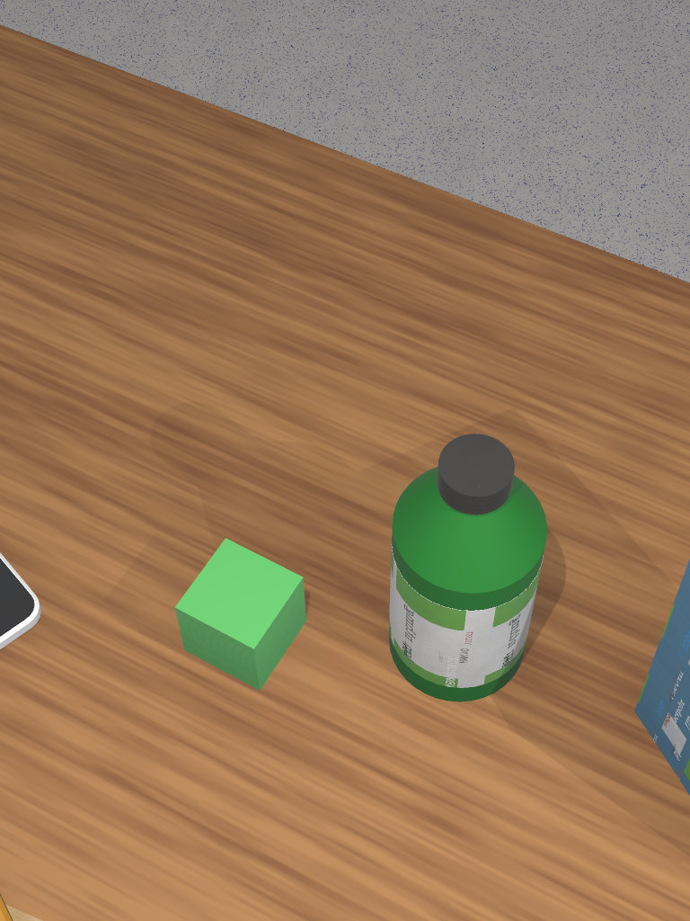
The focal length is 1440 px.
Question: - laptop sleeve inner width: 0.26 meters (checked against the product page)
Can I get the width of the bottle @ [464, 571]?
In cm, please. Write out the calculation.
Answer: Distance ~ 60.6 cm
Edges: (391, 564), (540, 570)
Span in pixels = sqrt((540 - 391)**2 + (570 - 564)**2) = 149 px
True span = distance * span in pixels / focal length = 60.6 * 149 / 1440 = 6.3 cm
